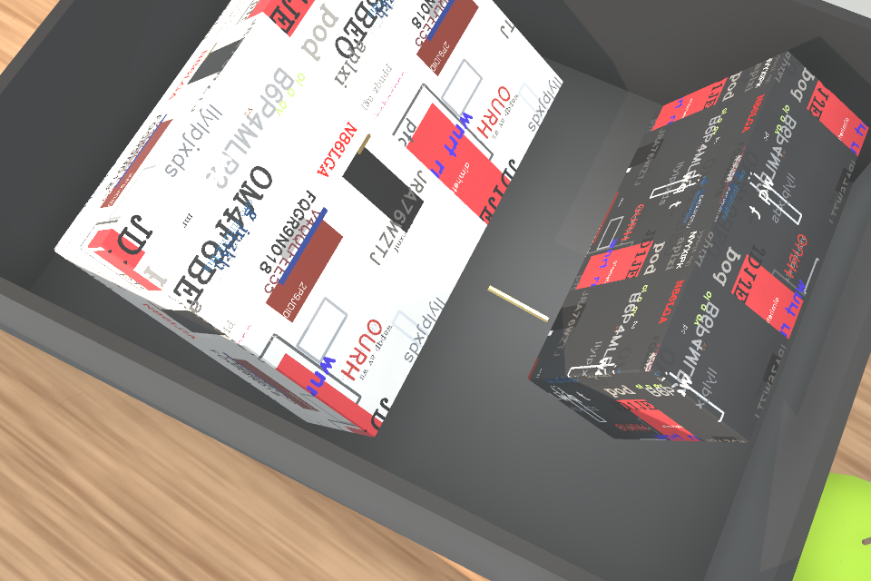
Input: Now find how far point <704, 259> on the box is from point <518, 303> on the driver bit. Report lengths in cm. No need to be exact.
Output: 13
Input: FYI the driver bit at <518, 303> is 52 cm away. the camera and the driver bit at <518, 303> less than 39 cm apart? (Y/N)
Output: N
